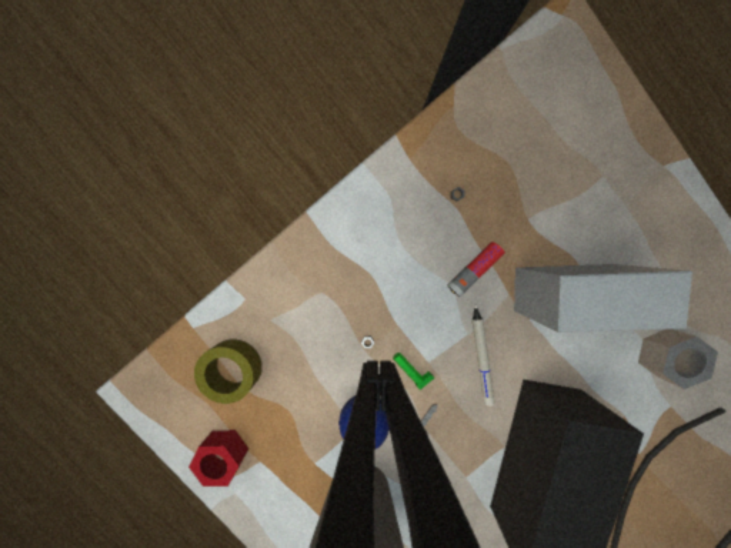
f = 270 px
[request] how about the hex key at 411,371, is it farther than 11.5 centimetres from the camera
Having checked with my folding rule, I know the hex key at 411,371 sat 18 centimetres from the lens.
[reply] yes
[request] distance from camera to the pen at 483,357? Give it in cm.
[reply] 17.7 centimetres
